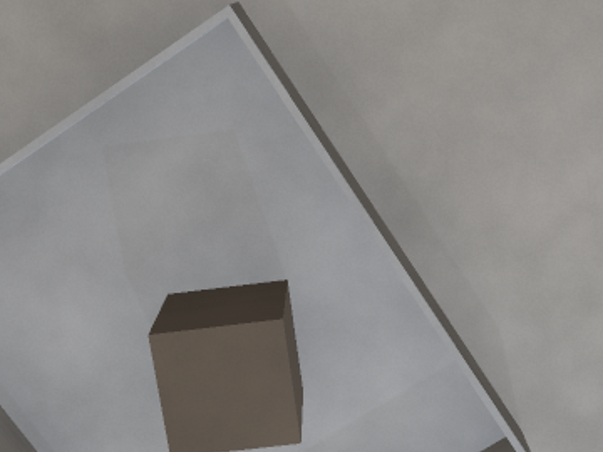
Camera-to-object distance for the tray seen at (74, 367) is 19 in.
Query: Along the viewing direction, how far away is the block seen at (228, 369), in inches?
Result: 16.6 in from the camera.
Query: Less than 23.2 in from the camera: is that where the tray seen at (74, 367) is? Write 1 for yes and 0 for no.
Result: 1
